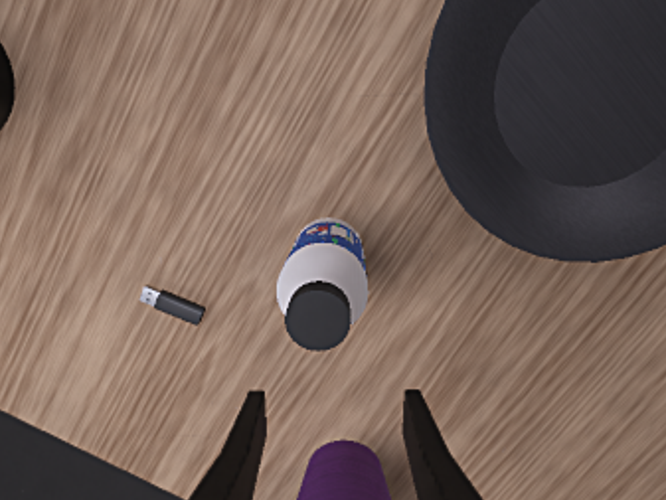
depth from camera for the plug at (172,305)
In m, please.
About 0.32m
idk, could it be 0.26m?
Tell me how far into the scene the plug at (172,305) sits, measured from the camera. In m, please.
About 0.32m
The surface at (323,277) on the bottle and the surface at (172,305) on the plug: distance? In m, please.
About 0.16m
